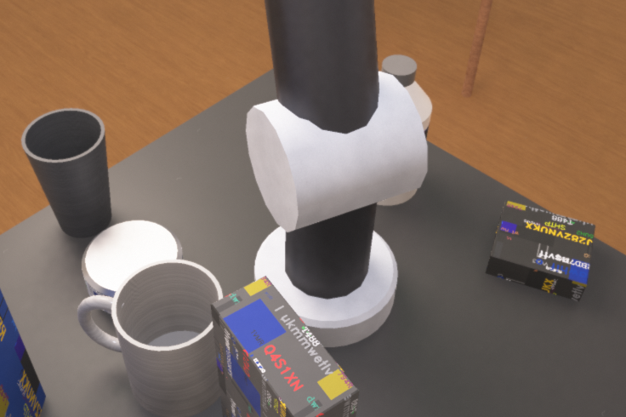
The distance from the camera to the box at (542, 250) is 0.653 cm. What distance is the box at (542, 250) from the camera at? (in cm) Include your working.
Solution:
0.653 cm can't be right, so I'll go by the picture.
True size ≈ 8.0 cm
Edges: (495, 238), (589, 263)
Size in pixels = √((589 - 495)² + (263 - 238)²) = 97 px
Focal length ≈ 750 px
Distance from the camera = focal length · true size / size in pixels = 750 · 8.0 / 97 = 61.9 cm
